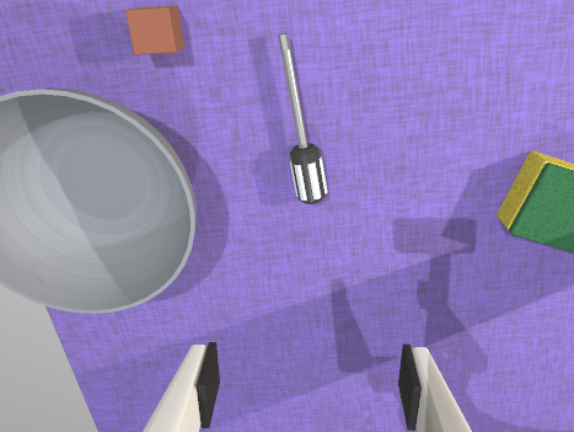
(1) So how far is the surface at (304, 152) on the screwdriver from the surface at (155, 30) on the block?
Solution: 0.126 m
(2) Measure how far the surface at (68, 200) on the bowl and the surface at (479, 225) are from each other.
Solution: 0.334 m
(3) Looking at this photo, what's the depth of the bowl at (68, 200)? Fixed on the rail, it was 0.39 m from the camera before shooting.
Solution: 0.39 m
